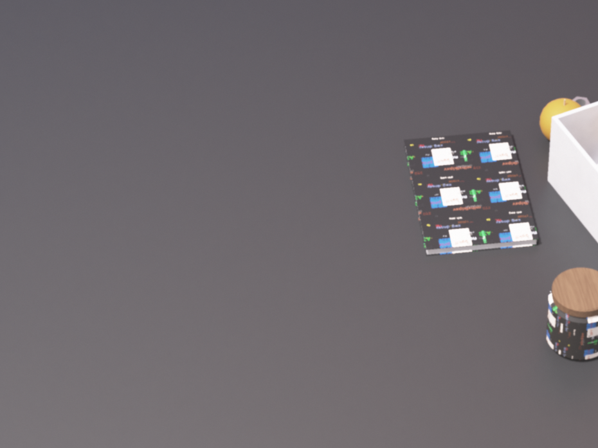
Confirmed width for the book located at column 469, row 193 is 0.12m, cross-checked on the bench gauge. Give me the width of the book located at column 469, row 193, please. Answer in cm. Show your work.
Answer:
Physical size ≈ 12.0 cm (from the question)
There's nothing to calculate: the width is 12.0 cm.
